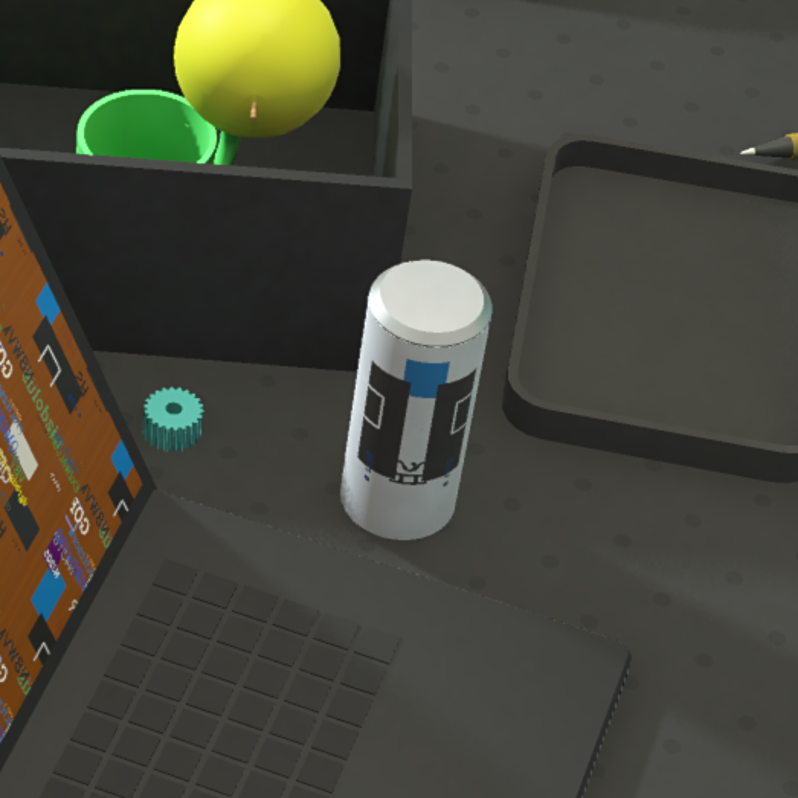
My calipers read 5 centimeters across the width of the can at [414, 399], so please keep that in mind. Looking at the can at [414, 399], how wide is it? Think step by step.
Physical size = 5.0 cm (from the question)
So the width is 5.0 cm.
